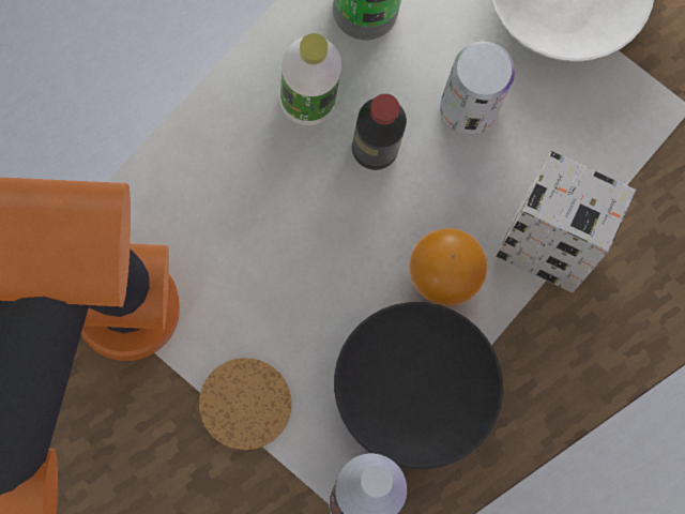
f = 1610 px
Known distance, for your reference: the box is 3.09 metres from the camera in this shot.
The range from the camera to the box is 3.09 metres.
